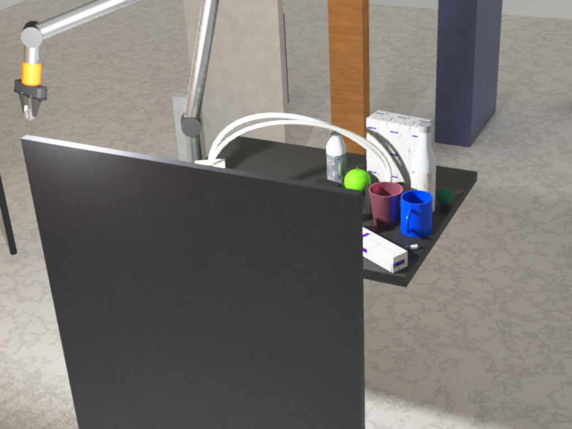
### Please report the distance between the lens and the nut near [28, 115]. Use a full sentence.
The nut near [28, 115] is at a depth of 2.33m.

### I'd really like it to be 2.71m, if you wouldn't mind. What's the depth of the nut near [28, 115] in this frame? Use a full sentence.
The z-distance from the camera to the nut near [28, 115] is 2.33m.

